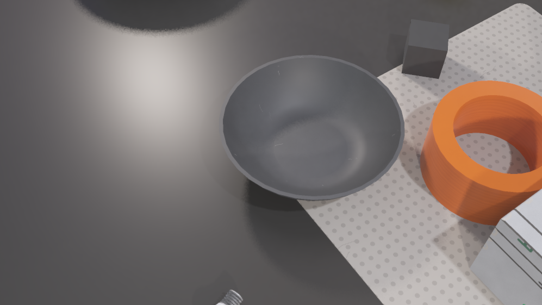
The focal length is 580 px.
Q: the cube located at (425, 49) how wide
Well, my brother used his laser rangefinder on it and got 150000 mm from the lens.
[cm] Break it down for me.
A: 150000 mm can't be right, so I'll go by the picture.
Depth ≈ 50.6 cm
Edge pixels: (405, 45), (447, 52)
Size in the image = √((447 − 405)² + (52 − 45)²) = 43 px
Physical size = depth × size in the image / focal length = 50.6 × 43 / 580 = 3.8 cm
